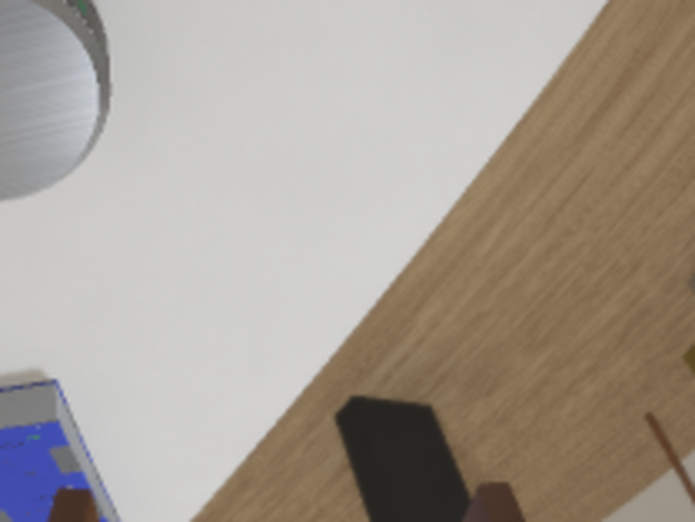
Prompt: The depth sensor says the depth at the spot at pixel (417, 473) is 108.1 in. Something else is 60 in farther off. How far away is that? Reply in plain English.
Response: It works out to 168.1 in.

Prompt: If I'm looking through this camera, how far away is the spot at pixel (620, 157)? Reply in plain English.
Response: Measured from the camera, the spot at pixel (620, 157) is 93.8 in away.

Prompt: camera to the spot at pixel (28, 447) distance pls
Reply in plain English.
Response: The distance from the camera to the spot at pixel (28, 447) is 17.1 in.

